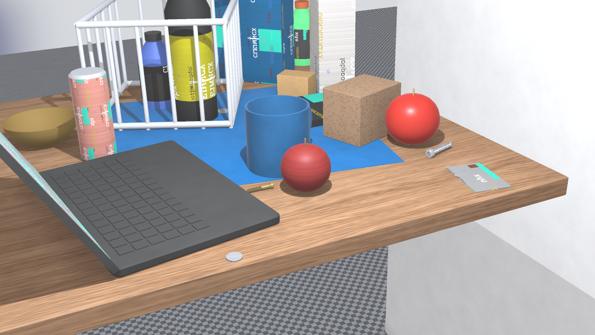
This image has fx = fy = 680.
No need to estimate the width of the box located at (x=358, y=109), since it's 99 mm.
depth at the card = 942 mm
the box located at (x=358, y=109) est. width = 99 mm
